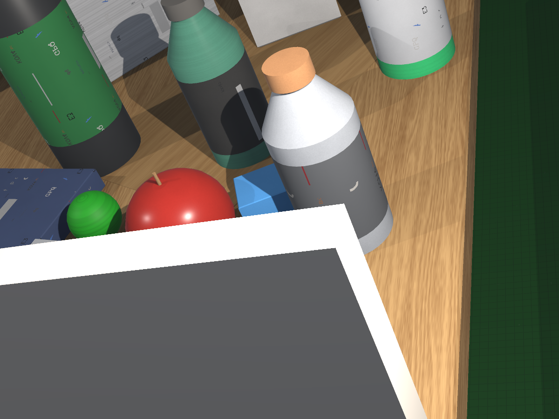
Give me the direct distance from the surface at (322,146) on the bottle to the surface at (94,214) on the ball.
Just about 0.223 meters.
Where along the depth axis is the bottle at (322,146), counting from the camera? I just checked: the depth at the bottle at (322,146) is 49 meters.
49 meters can't be right. It looks like about 0.513 meters.
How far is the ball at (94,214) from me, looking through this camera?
About 0.653 meters.
